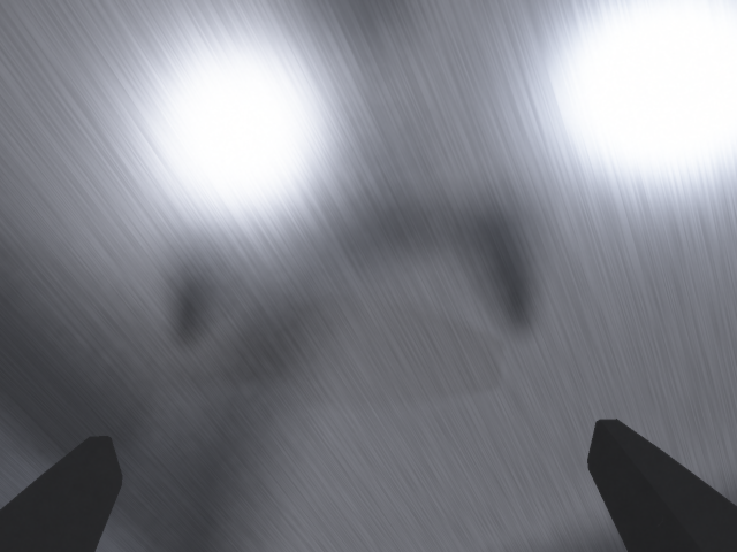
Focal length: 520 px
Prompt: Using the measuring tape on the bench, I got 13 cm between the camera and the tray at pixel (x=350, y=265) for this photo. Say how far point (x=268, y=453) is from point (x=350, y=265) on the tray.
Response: 6.7 cm

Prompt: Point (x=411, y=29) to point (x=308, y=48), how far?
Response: 2.2 cm

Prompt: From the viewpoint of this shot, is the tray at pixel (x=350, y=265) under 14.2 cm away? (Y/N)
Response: Y

